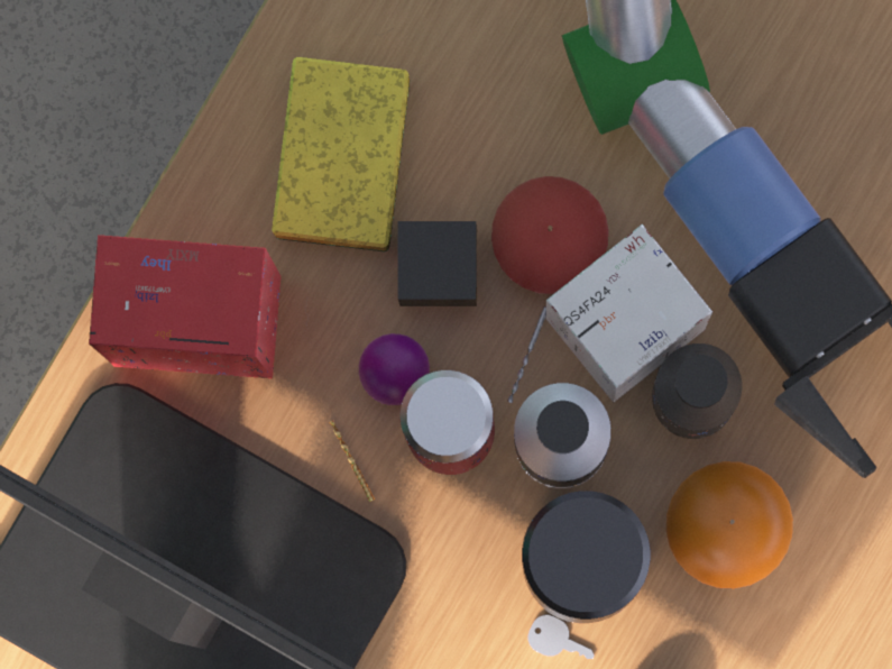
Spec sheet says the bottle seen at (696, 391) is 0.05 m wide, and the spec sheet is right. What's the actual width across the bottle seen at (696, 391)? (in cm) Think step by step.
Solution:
Physical size = 5.0 cm (from the question)
So the width is 5.0 cm.
